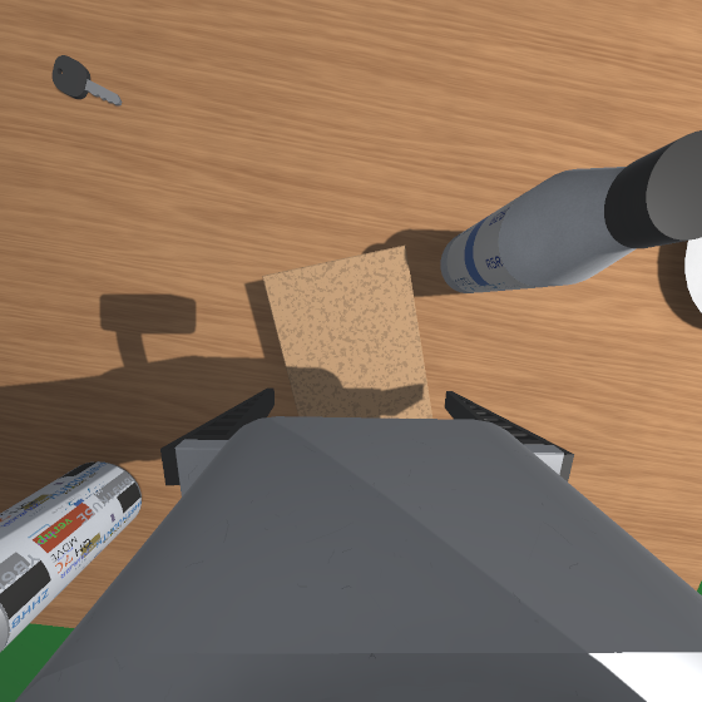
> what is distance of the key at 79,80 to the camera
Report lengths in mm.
192 millimetres
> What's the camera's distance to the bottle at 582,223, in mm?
98 millimetres
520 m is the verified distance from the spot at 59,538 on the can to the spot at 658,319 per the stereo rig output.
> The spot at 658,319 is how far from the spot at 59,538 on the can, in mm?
That 520 m doesn't fit this picture. I'd estimate 515 millimetres.
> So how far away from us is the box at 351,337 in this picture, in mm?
180 millimetres
